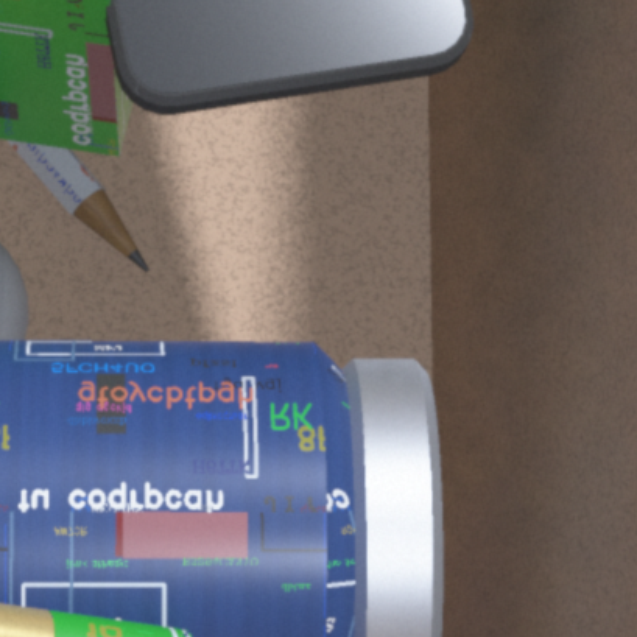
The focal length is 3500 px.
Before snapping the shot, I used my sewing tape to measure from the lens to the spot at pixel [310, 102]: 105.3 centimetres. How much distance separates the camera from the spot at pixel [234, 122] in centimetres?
104.5 centimetres
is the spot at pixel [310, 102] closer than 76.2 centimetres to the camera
No
